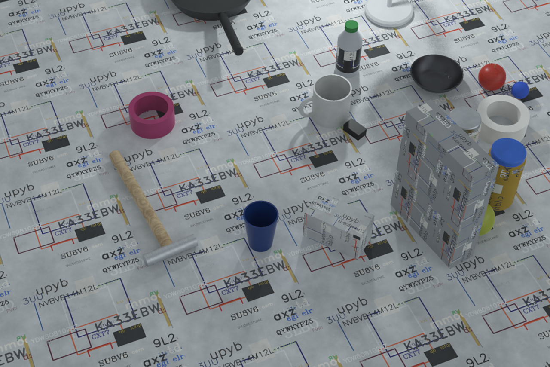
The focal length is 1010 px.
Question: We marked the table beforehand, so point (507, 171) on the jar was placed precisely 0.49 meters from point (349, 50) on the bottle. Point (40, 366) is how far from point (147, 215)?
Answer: I get 0.38 meters.

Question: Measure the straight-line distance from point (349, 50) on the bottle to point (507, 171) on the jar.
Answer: Straight line: 0.49 meters.

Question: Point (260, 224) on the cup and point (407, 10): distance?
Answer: 0.76 meters

